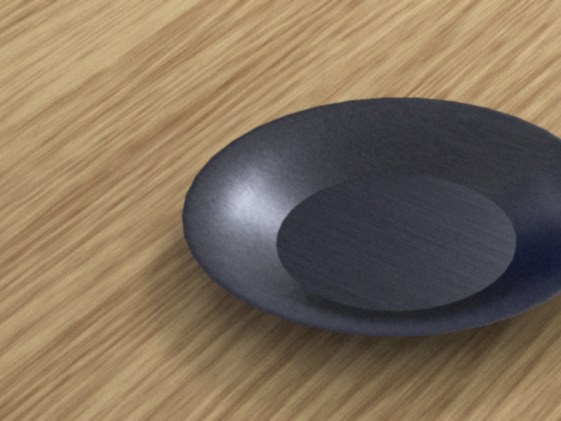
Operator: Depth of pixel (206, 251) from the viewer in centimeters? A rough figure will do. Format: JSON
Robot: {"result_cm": 95}
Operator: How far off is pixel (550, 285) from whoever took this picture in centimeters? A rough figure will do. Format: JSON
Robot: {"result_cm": 92}
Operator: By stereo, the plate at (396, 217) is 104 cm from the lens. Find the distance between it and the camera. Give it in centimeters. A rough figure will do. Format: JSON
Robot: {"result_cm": 104}
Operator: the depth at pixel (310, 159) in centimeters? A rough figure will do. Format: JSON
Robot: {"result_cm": 107}
